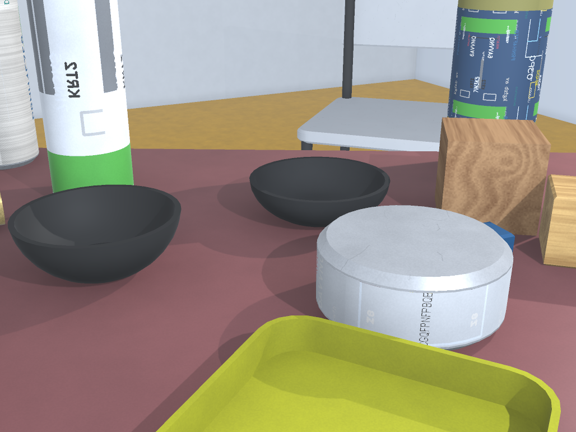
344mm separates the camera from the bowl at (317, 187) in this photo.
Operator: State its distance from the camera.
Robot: You said it's 344mm.
